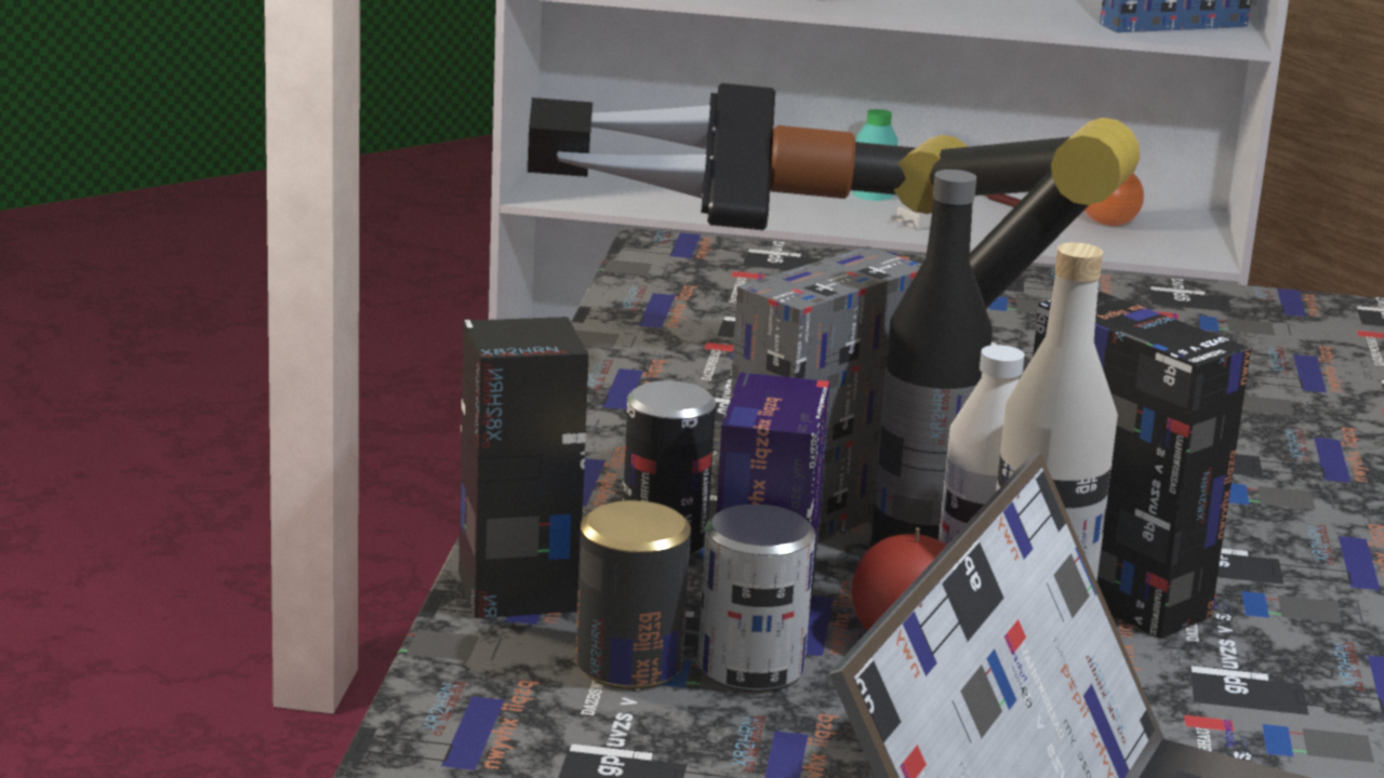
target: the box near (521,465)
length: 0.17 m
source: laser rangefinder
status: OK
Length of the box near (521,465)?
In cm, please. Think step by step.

Real span = 17.0 cm (given)
Answer: 17.0 cm
